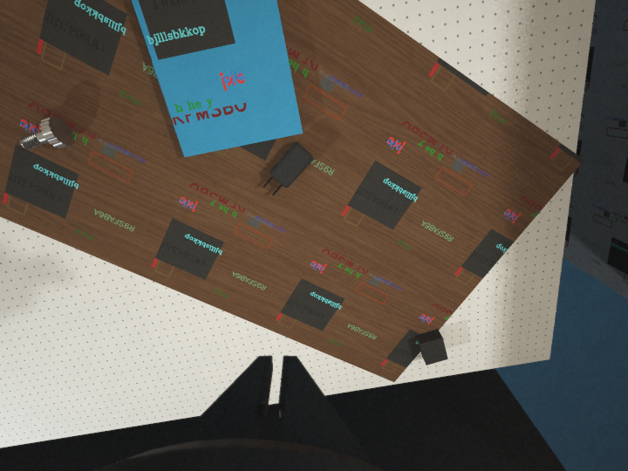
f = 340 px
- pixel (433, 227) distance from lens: 387 mm
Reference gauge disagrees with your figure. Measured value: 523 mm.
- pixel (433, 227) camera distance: 523 mm
